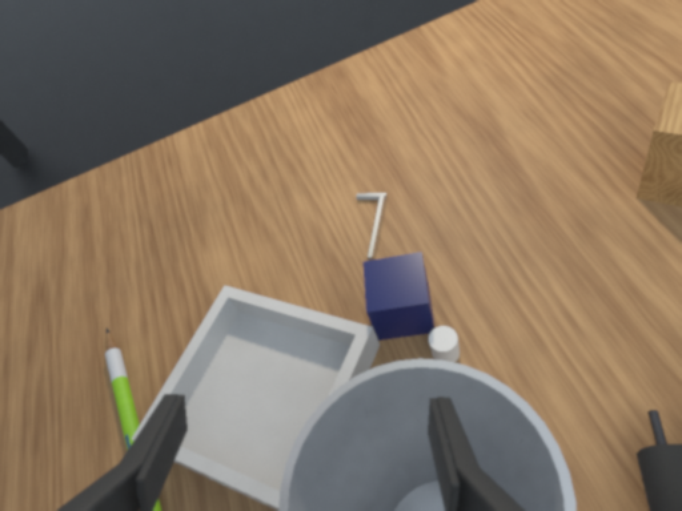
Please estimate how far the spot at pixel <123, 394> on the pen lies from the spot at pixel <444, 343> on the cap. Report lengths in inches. I'd say 7.2 in.
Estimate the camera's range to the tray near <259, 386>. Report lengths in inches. 12.1 in.
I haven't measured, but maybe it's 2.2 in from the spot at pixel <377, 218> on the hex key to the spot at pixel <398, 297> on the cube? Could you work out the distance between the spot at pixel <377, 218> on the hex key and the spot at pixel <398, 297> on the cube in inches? The distance is about 3.3 in.
